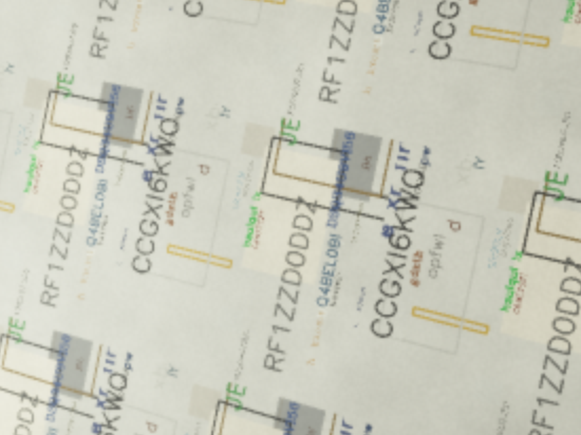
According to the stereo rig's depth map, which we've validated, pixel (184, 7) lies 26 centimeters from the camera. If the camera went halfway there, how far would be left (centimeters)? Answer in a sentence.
That would be 13 centimeters.
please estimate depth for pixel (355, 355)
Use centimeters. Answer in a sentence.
The depth is 24 centimeters.
